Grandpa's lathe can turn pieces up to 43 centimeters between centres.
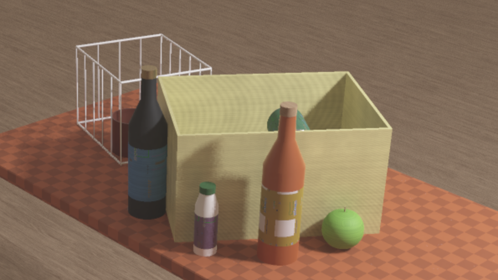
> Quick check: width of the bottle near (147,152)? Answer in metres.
0.07 m
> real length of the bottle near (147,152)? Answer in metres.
0.31 m
